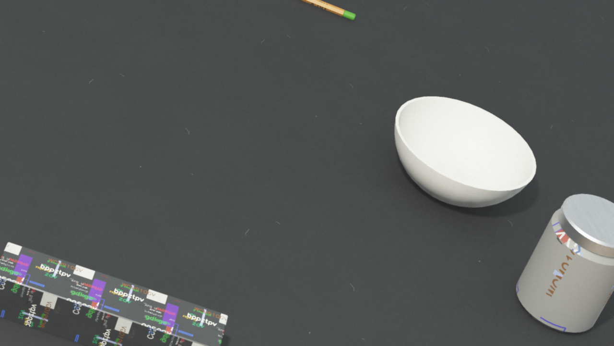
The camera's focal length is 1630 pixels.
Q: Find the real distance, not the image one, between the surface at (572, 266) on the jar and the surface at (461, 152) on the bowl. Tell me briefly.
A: Estimated: 0.26 m.
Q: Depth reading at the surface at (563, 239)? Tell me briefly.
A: Roughly 1.5 m from the viewpoint.
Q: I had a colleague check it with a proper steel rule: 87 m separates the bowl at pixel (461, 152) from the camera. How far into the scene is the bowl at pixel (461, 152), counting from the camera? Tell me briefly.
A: It looks closer to 1.71 m, so I'd double-check that 87 m.
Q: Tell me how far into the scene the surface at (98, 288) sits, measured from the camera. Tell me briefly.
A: 1.32 m.
